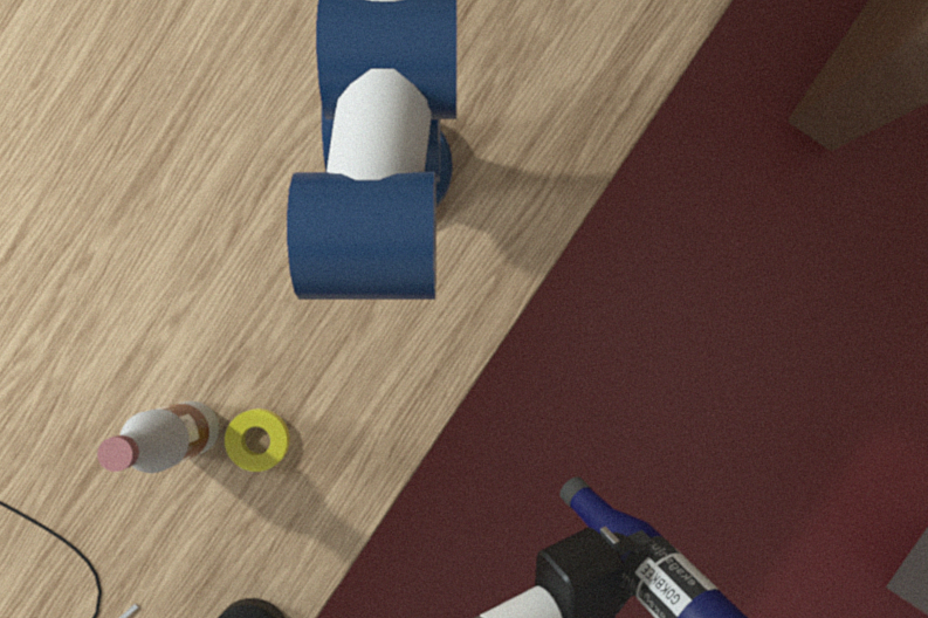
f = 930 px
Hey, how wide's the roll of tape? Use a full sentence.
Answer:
The true width of the roll of tape is 7 cm.
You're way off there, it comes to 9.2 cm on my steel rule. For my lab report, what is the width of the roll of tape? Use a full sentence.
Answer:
The roll of tape has a width of 9.2 cm.
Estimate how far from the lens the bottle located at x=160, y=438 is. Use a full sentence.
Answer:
Seen from the camera, the bottle located at x=160, y=438 lies at a depth of 113 cm.
